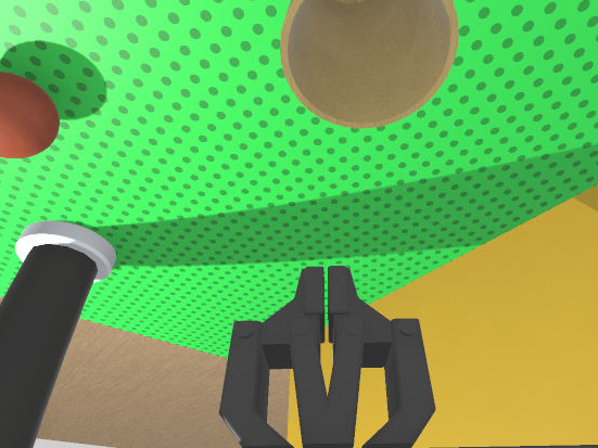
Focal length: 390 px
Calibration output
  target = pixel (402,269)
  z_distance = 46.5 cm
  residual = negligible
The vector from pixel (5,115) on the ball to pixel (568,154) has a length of 41.9 cm.
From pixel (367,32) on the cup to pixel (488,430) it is 43 cm.
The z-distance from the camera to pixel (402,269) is 46.5 cm.
